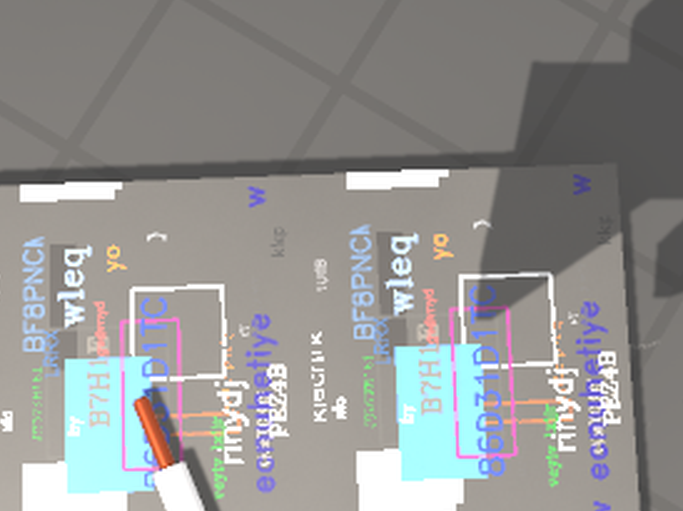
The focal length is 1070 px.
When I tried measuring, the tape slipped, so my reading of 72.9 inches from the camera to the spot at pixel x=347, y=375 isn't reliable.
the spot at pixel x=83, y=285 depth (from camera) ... 10.2 inches.
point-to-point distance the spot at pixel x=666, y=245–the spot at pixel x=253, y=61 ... 4.6 inches.
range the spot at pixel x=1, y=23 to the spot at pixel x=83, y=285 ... 3.1 inches.
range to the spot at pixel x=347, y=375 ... 10.1 inches.
